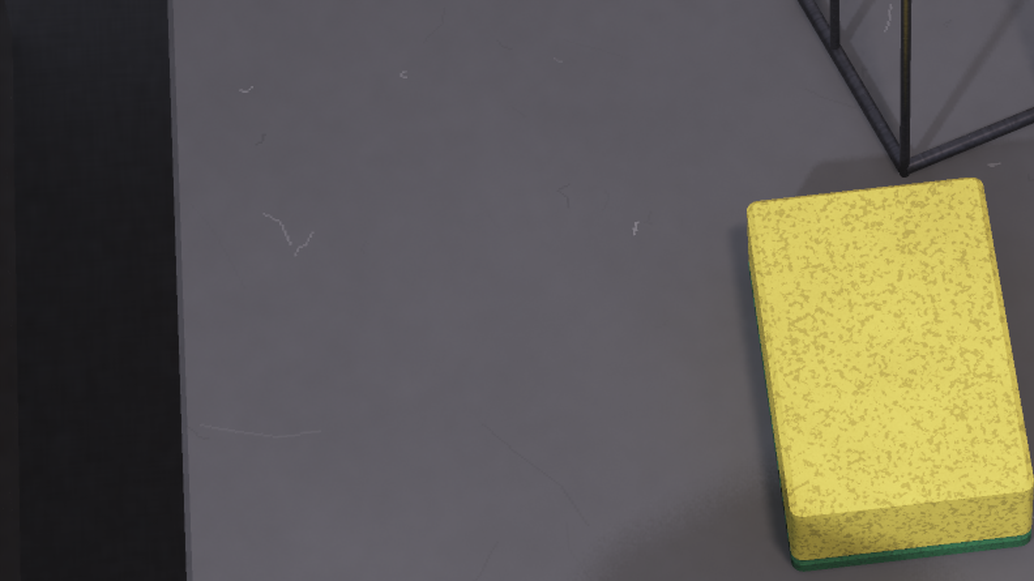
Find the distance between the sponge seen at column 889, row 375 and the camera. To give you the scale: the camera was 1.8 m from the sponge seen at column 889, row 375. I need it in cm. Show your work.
Depth = 180.0 cm, as given
Answer: 180.0 cm
